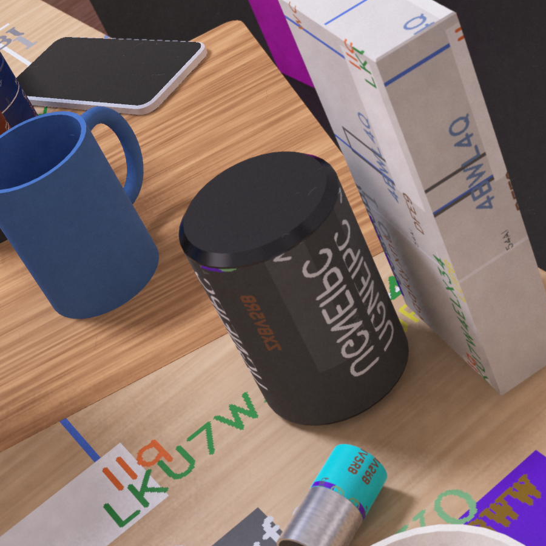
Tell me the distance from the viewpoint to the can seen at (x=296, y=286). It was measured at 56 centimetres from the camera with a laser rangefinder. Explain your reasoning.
Depth ~ 56.0 cm (given)
Answer: 56.0 cm
